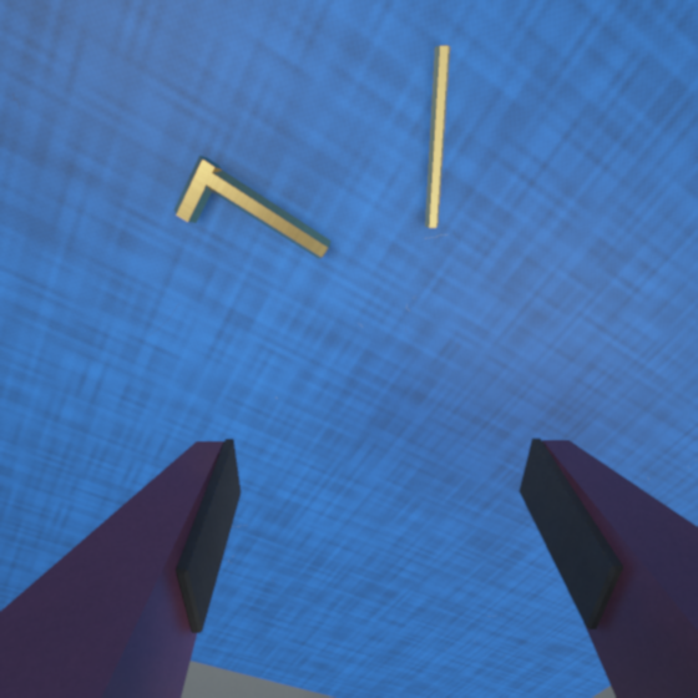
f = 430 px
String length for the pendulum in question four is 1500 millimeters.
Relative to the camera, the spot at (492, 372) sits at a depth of 184 millimeters.
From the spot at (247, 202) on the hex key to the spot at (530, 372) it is 132 millimeters.
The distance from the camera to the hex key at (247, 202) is 141 millimeters.
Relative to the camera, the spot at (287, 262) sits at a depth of 158 millimeters.
